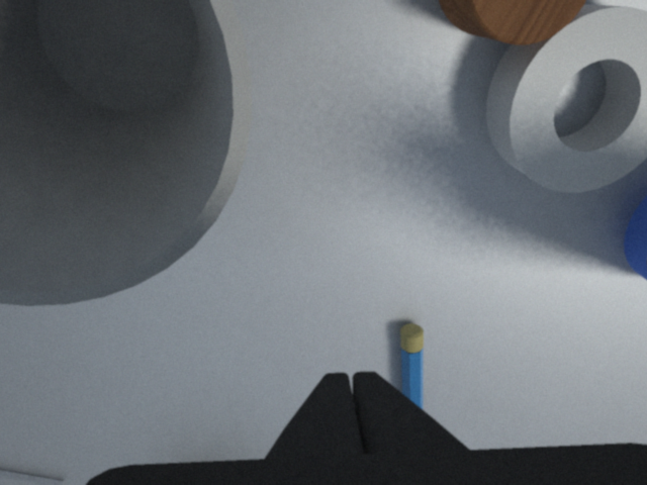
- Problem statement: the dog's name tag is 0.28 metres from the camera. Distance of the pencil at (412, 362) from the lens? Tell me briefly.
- 0.23 metres, roughly.
